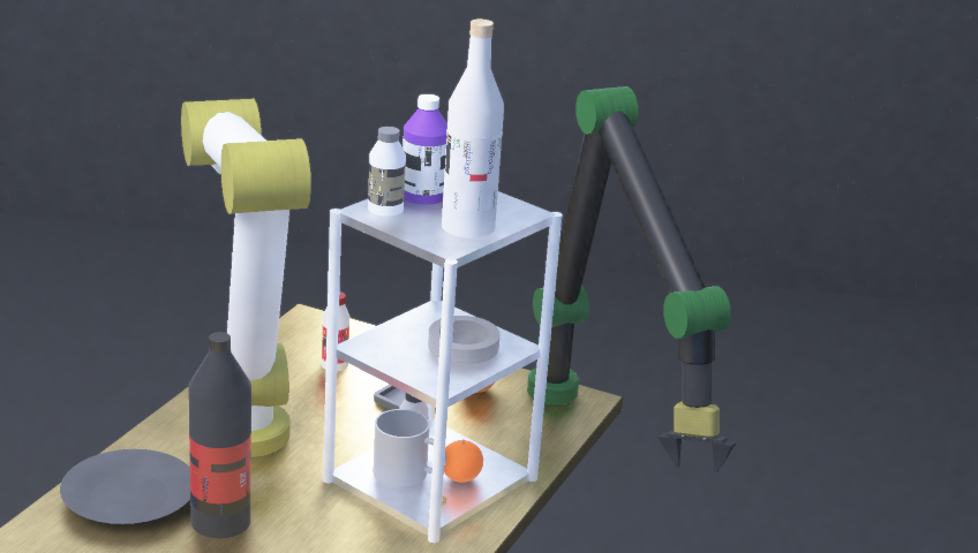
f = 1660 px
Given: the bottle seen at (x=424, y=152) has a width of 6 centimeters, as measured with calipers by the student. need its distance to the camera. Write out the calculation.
Real size: about 6.0 cm (given)
Edge pixels: (402, 148), (445, 150)
Size in pixels = sqrt((445 - 402)^2 + (150 - 148)^2) = 43 px
Depth = focal length * real size / size in pixels = 1660 * 6.0 / 43 = 231.6 cm
